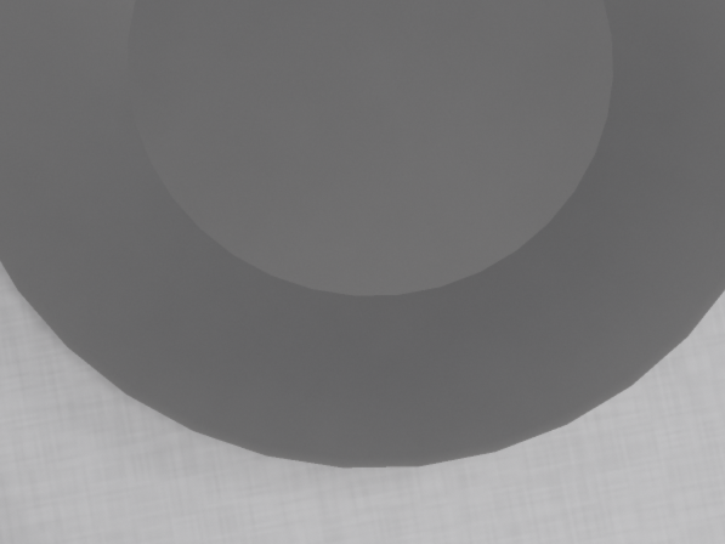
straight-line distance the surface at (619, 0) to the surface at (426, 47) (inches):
2
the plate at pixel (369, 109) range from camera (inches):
34
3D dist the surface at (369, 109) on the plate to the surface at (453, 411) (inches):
4
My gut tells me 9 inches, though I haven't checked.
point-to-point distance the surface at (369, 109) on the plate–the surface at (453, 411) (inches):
4
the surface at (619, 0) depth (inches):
35
